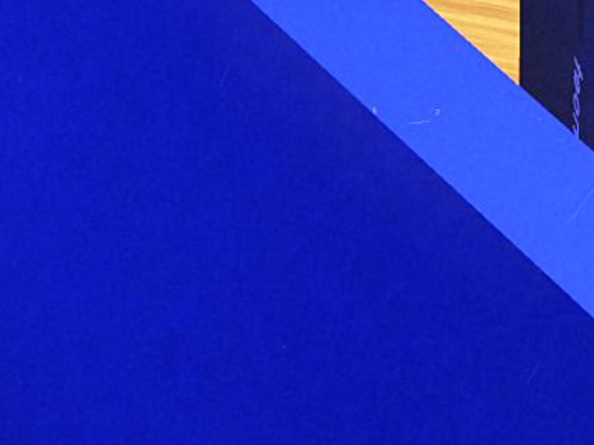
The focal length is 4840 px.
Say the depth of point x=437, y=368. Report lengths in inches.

16.8

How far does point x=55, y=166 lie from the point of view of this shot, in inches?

19.2

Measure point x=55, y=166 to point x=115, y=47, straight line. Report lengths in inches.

1.1

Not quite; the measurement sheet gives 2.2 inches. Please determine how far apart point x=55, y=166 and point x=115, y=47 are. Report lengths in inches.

2.2

